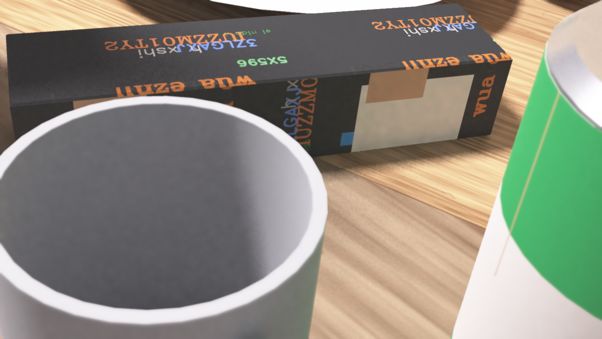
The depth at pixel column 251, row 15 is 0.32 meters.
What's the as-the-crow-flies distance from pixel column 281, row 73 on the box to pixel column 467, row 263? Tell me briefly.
It comes to 0.076 meters.
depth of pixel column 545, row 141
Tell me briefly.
0.128 meters from the camera.
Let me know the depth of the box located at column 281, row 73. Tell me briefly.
0.228 meters from the camera.
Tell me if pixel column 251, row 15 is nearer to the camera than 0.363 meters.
Yes.
